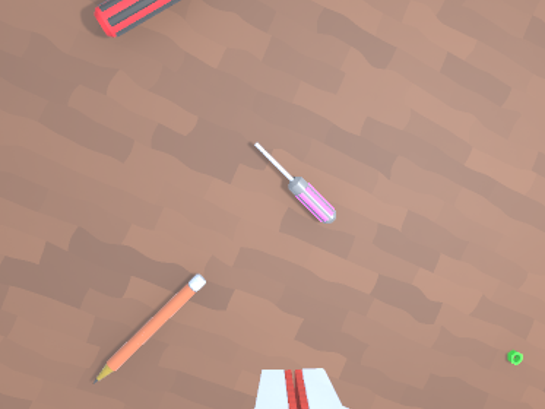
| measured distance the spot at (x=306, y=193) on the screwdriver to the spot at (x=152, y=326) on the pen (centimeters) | 14 |
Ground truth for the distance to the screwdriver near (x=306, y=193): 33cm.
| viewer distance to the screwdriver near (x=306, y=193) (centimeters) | 33 |
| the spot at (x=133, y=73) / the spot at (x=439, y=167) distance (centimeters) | 22.5 |
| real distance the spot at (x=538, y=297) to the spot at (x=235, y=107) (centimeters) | 28.1 |
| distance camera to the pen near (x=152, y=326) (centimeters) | 32.4 |
